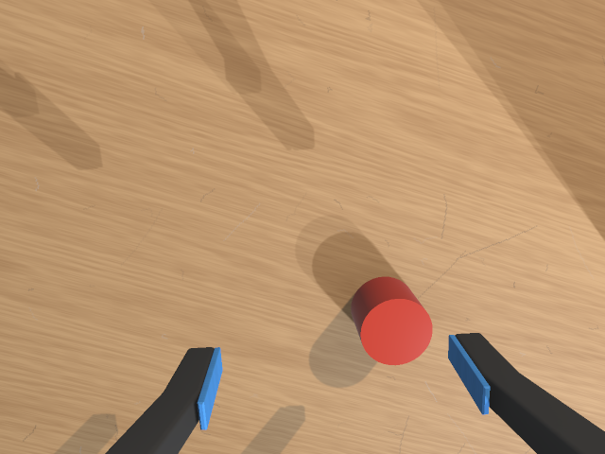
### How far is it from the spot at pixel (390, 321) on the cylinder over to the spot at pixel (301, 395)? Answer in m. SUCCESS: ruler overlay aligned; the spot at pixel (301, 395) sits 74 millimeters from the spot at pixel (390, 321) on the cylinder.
0.074 meters

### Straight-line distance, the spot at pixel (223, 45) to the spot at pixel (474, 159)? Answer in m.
0.128 meters

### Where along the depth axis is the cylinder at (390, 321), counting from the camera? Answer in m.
0.215 meters

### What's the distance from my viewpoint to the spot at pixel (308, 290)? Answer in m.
0.24 meters

